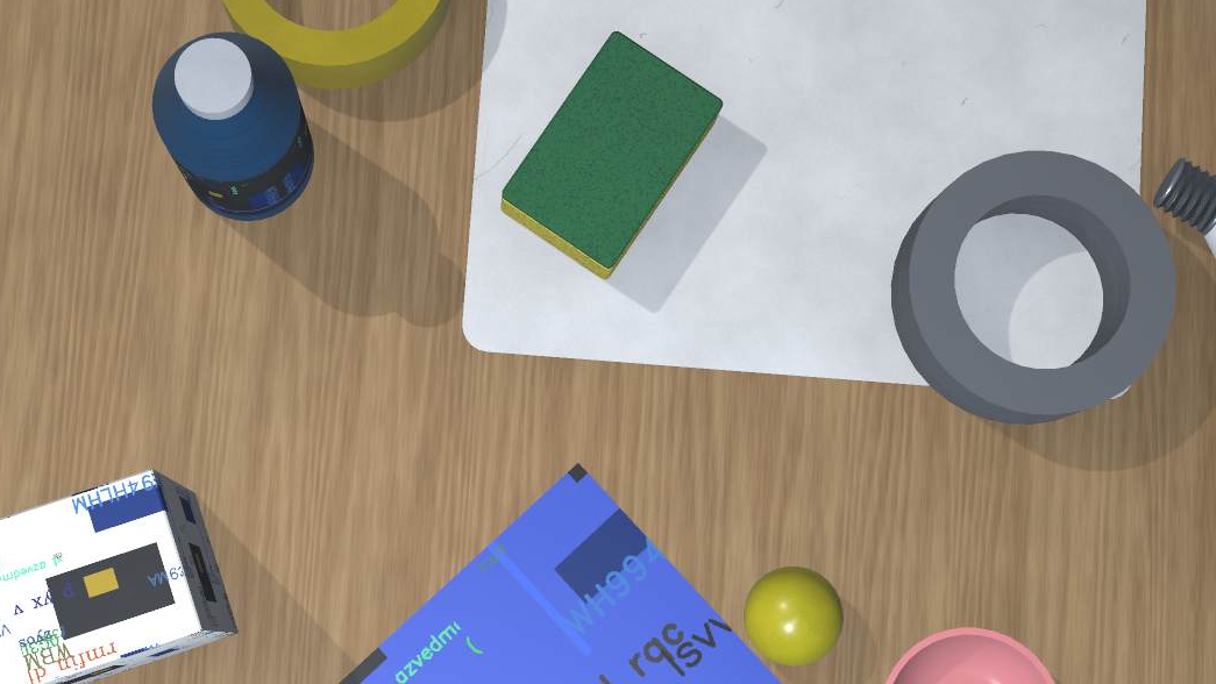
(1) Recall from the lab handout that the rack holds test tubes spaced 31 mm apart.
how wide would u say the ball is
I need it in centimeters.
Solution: about 4.2 centimeters
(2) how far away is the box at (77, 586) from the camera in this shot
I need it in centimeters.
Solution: about 96.7 centimeters
